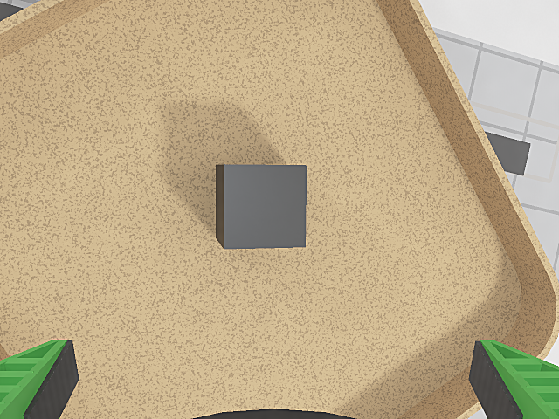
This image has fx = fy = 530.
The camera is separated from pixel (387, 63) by 27.7 cm.
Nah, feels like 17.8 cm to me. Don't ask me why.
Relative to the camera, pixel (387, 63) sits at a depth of 27.7 cm.
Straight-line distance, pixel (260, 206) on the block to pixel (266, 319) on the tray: 7.2 cm.
